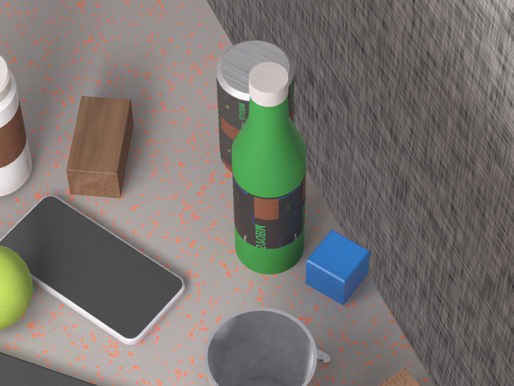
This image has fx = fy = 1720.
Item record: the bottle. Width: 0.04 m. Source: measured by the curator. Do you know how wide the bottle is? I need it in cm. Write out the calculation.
Actual span ≈ 4.0 cm (as stated)
Answer: 4.0 cm
